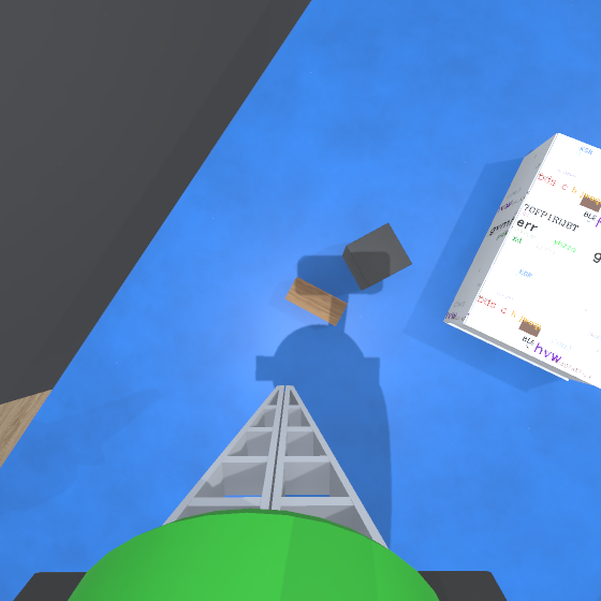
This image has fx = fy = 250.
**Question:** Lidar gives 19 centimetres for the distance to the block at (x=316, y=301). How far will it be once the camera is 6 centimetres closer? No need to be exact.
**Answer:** It works out to 13 centimetres.

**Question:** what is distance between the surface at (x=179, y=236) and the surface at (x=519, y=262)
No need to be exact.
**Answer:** Taking depth into account, the surface at (x=179, y=236) and the surface at (x=519, y=262) are 26 centimetres apart.

